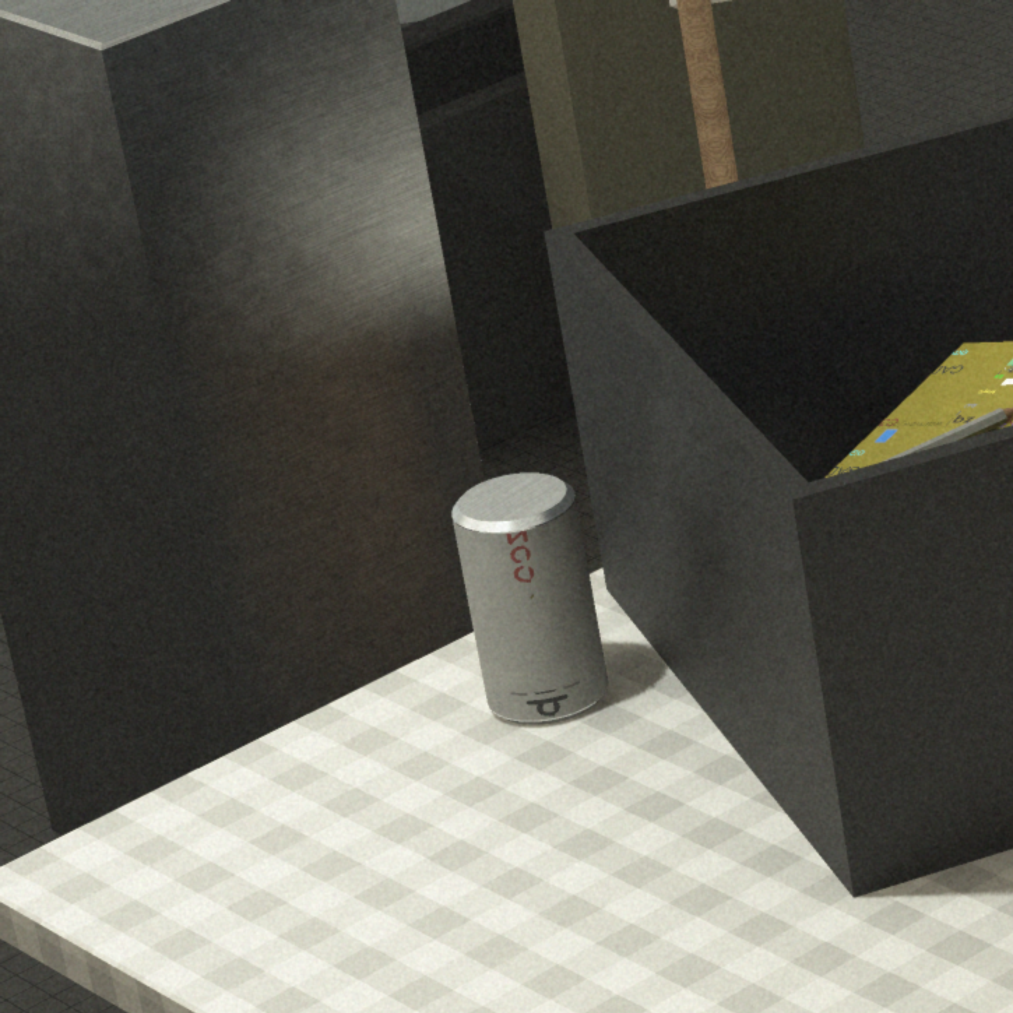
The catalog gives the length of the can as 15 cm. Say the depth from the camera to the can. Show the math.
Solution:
Actual size ≈ 15.0 cm (as stated)
Opposite edges: (508, 476), (553, 722)
Size in pixels = √((553 - 508)² + (722 - 476)²) = 250 px
Focal length ≈ 4790 px
Distance = focal length × actual size / size in pixels = 4790 × 15.0 / 250 = 287.4 cm
